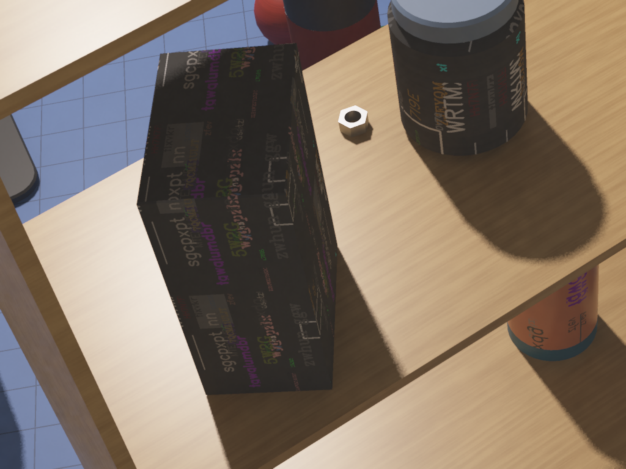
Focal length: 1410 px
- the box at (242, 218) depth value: 623 millimetres
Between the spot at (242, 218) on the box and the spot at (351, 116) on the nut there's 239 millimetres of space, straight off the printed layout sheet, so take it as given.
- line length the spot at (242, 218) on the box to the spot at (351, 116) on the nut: 239 millimetres
